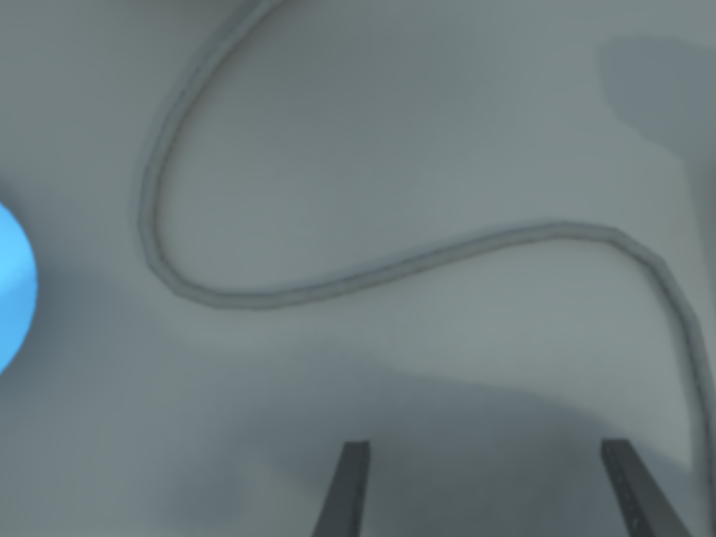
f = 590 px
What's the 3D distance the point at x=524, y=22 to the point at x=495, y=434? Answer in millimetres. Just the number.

105

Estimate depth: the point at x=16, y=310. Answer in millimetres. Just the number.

143

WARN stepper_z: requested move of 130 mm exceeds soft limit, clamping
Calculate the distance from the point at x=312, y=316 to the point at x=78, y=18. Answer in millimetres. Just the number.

97

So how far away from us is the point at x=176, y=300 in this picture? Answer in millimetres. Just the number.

146

